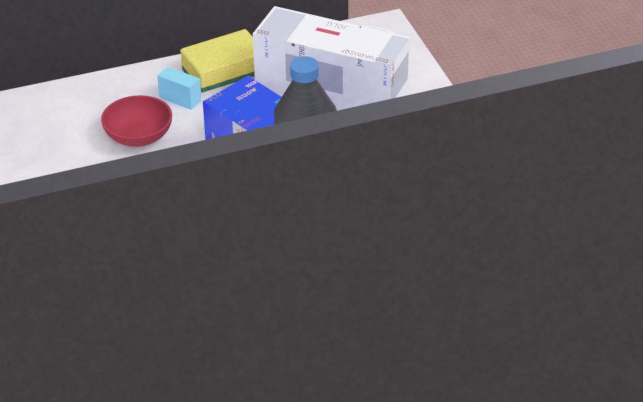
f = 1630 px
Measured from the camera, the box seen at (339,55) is 190 cm away.
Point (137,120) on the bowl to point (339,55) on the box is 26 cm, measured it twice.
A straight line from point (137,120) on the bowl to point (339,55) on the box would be 26 cm long.
